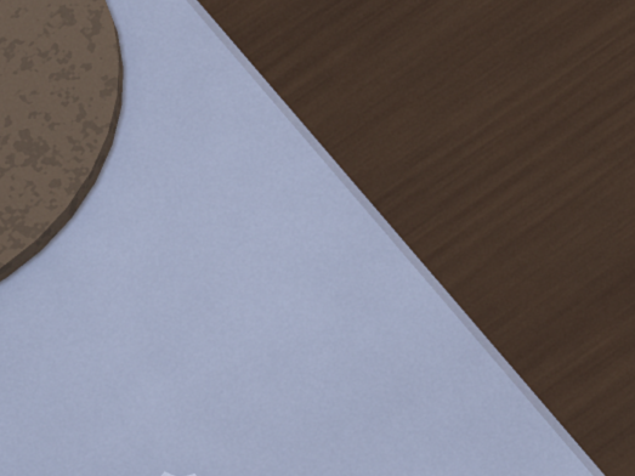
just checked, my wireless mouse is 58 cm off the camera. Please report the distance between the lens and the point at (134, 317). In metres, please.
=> 0.622 m.
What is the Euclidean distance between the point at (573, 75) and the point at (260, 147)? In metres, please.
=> 1.046 m.
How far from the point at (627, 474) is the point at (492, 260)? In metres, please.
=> 0.13 m.
